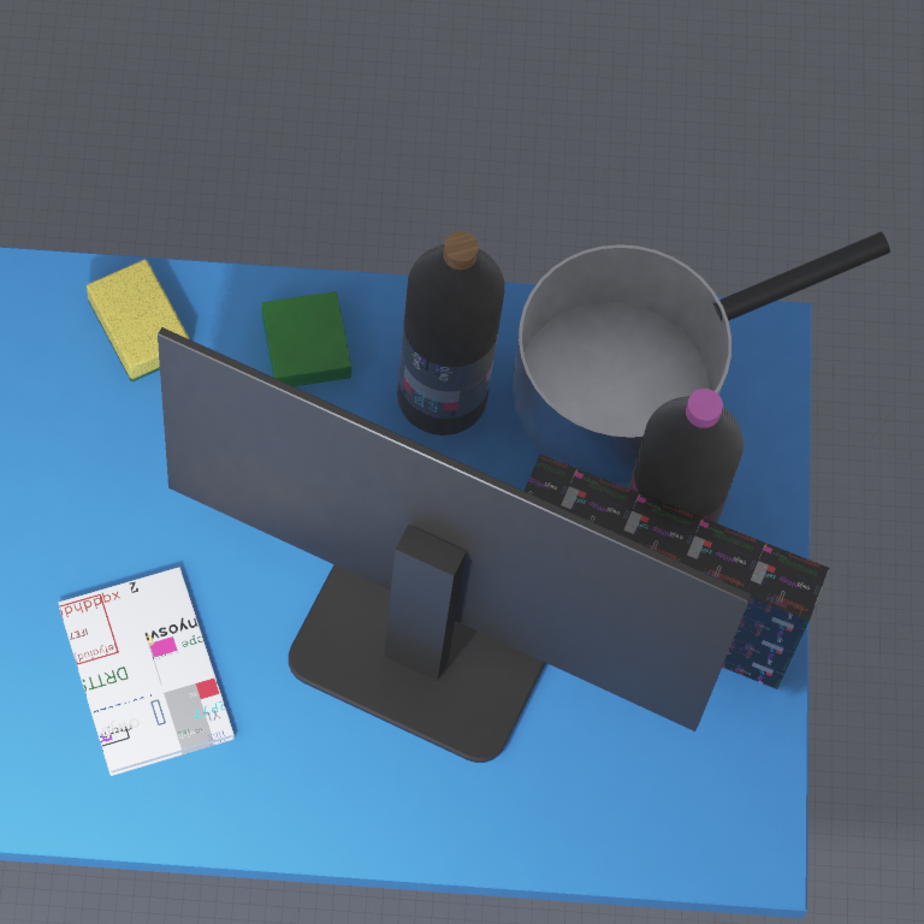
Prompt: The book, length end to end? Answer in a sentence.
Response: The true length of the book, not its pixel size, is 0.18 meters.

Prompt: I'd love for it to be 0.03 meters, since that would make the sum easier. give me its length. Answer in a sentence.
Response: The overall length of the book works out to 0.18 meters.

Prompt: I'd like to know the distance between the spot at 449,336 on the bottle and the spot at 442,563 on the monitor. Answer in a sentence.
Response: In the real scene, the spot at 449,336 on the bottle and the spot at 442,563 on the monitor are separated by 0.25 meters, point to point.

